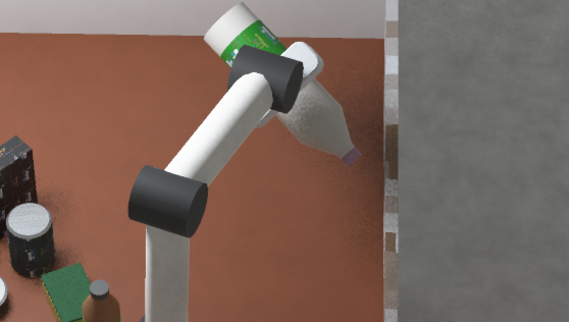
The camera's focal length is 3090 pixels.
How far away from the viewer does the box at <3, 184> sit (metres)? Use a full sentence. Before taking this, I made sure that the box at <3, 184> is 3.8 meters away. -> In camera coordinates, the box at <3, 184> has a depth of 3.8 m.
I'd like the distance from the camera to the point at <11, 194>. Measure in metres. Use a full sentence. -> The point at <11, 194> sits 3.83 m from the camera.
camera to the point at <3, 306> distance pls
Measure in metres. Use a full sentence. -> The range from the camera to the point at <3, 306> is 3.78 m.
